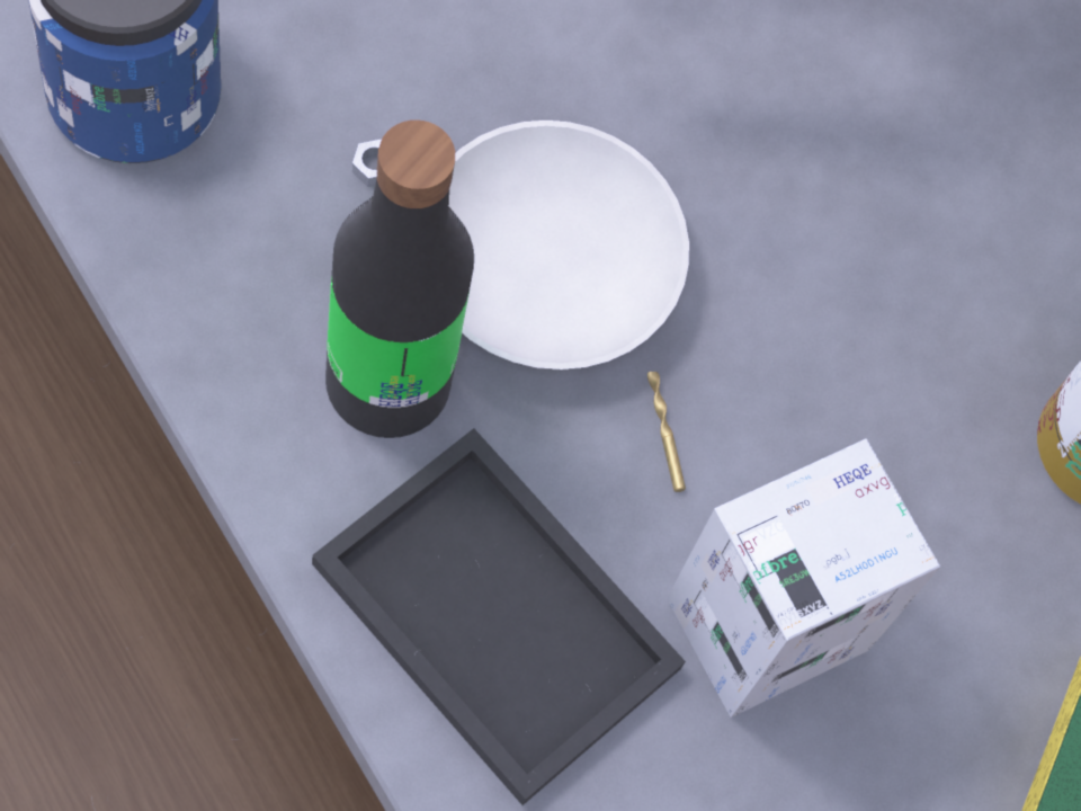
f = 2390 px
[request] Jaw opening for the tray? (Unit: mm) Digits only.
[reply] 100
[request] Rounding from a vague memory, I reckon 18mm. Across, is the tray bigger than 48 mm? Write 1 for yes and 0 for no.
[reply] 1
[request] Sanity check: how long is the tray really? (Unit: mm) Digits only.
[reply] 147
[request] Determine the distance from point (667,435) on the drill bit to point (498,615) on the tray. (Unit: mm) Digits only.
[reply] 121
